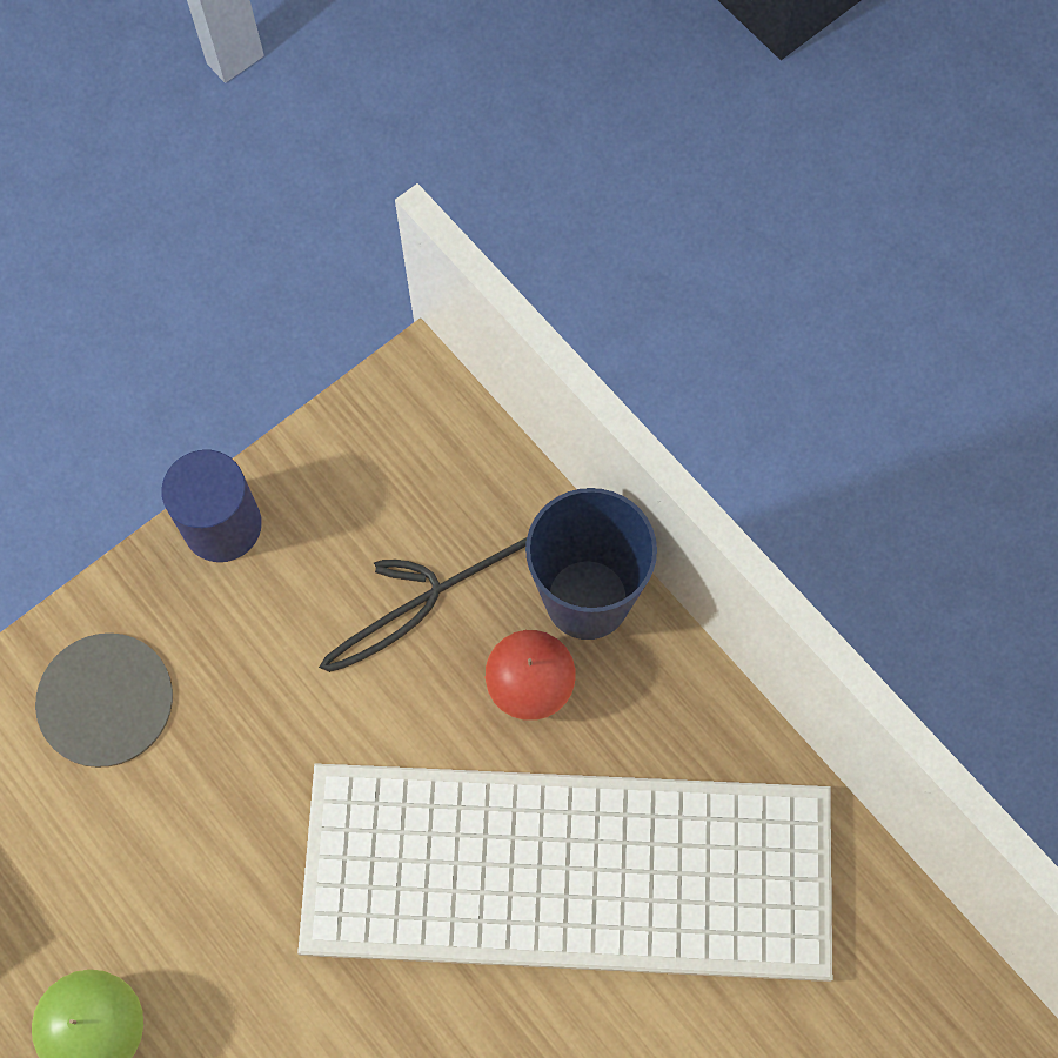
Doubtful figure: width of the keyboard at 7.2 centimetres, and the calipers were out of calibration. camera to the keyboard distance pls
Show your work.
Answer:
True size ~ 13.0 cm
Edges: (564, 967), (574, 774)
Size in pixels = sqrt((574 - 564)**2 + (967 - 774)**2) = 193 px
Focal length ~ 1740 px
Distance = focal length * true size / size in pixels = 1740 * 13.0 / 193 = 117.2 cm
